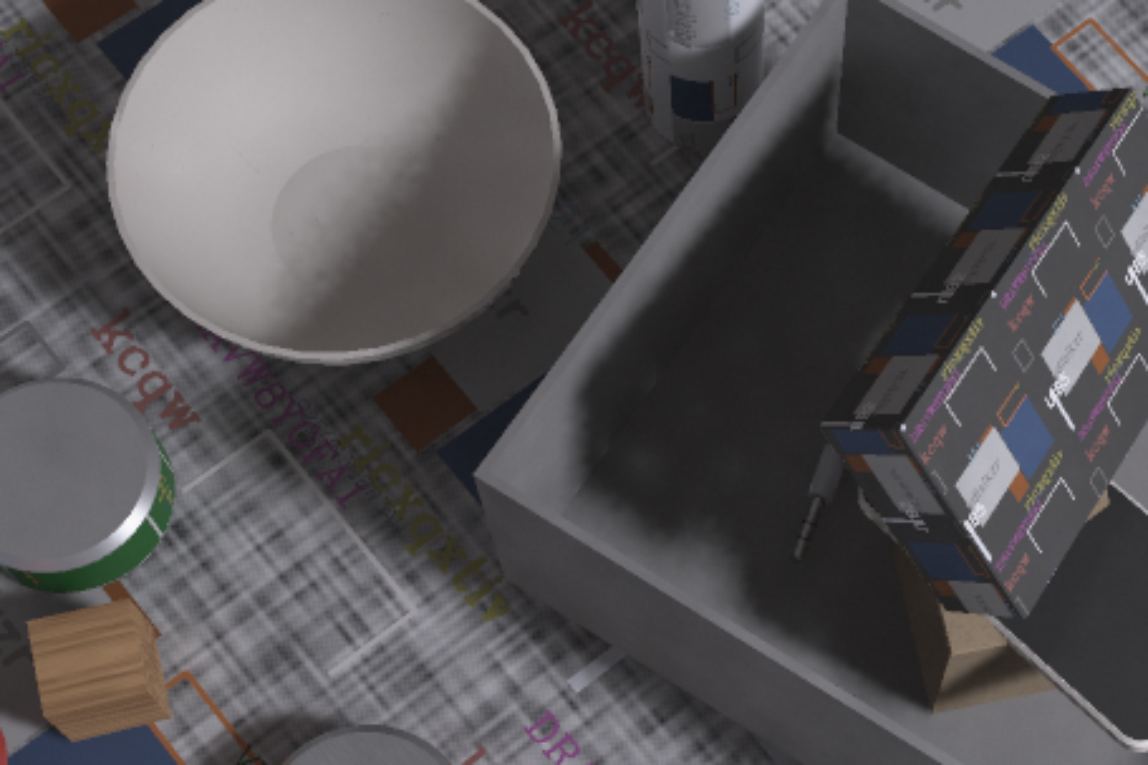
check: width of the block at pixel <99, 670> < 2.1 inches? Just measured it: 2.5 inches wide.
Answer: Nope
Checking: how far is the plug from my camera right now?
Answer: 51.2 inches
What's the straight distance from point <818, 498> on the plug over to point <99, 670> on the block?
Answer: 16.1 inches
